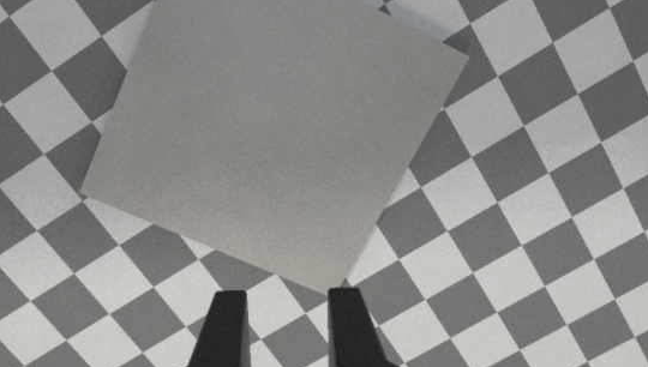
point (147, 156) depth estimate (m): 0.204
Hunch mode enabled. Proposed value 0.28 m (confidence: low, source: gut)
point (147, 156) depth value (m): 0.204
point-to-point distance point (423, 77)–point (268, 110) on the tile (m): 0.048
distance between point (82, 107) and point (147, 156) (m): 0.025
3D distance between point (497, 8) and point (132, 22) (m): 0.109
